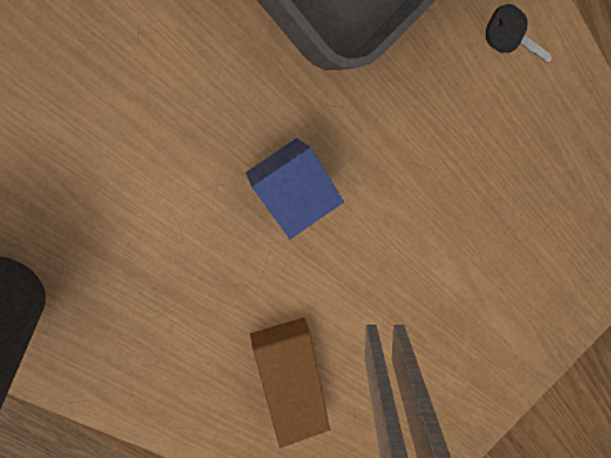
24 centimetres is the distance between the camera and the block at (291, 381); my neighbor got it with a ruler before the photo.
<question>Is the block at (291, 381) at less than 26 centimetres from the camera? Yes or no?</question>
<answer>yes</answer>
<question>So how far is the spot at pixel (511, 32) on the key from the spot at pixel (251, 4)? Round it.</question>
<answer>14 centimetres</answer>
